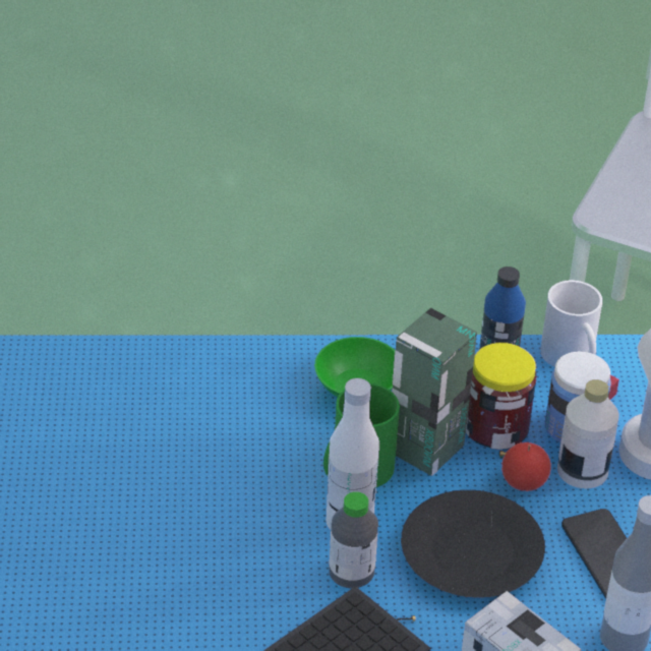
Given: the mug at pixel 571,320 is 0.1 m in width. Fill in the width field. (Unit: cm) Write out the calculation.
True size = 10.0 cm (your figure)
There's nothing to calculate: the width is 10.0 cm.
